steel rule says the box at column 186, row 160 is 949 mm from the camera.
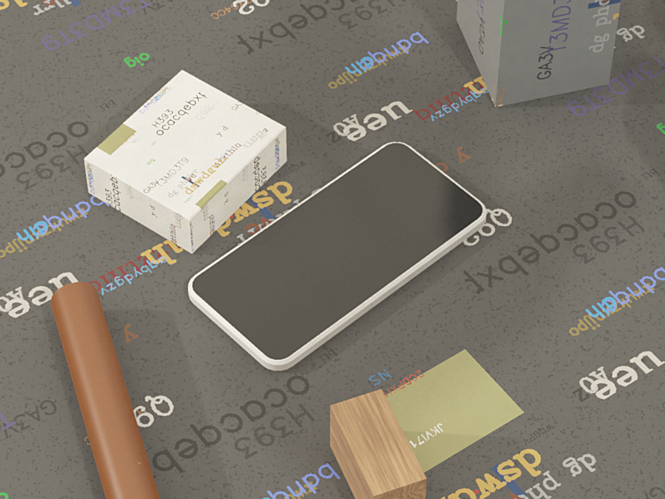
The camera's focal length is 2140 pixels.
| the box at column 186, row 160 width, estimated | 73 mm |
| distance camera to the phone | 936 mm |
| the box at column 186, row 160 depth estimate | 949 mm |
